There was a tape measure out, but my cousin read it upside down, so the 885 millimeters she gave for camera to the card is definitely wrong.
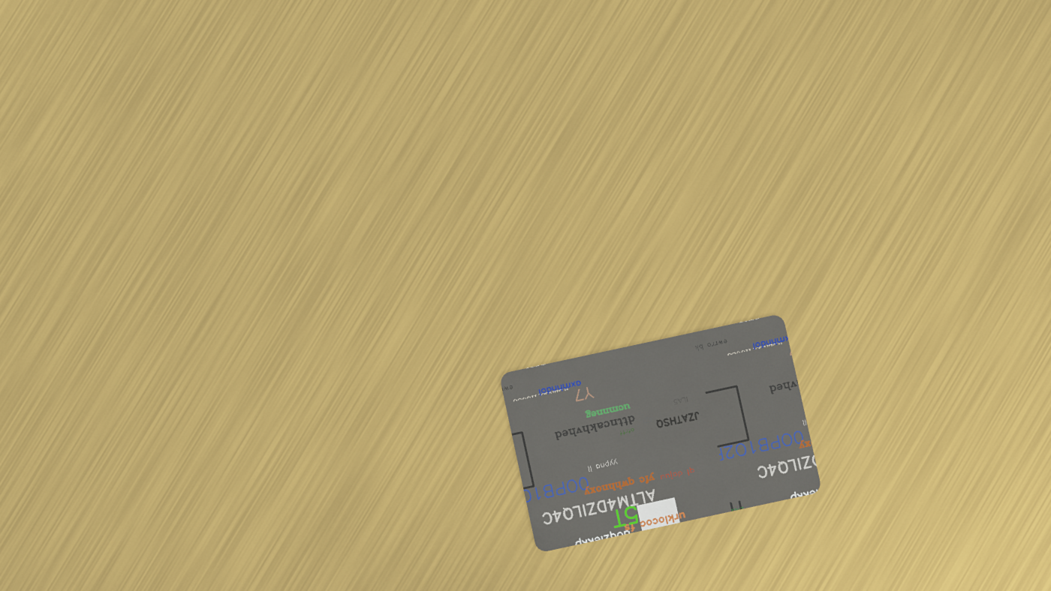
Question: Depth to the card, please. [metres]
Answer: The camera is separated from the card by 0.668 m.

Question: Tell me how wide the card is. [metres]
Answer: The card measures 0.054 m across.

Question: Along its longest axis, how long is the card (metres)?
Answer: The overall length of the card works out to 0.086 m.

